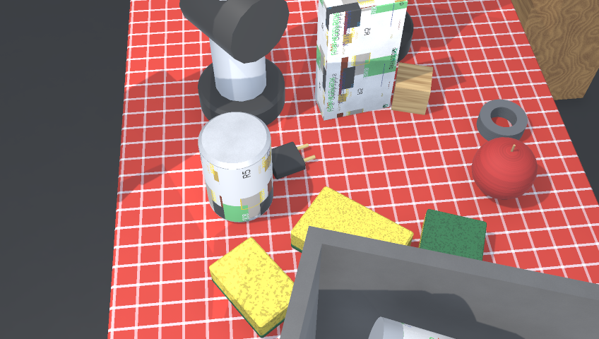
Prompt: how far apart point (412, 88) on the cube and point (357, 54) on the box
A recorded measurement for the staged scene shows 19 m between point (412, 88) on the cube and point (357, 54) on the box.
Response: About 0.096 m, going by the photo. Is 19 m a typo?

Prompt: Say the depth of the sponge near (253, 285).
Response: 0.663 m

